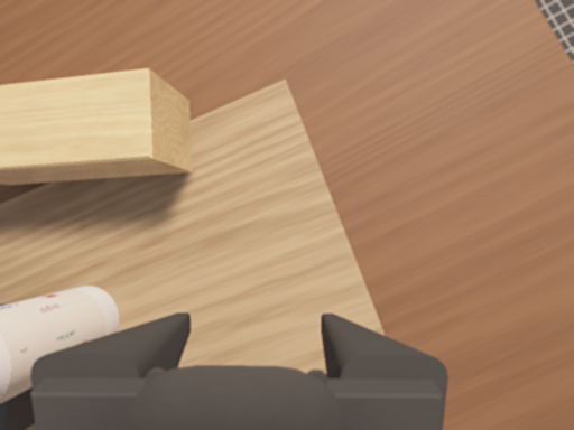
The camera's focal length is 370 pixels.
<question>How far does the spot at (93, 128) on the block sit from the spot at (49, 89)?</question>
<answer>3.6cm</answer>
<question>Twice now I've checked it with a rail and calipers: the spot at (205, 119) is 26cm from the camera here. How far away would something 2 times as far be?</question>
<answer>52cm</answer>
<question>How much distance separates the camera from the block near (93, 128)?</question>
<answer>20.8cm</answer>
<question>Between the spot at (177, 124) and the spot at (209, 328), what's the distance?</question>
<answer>13.9cm</answer>
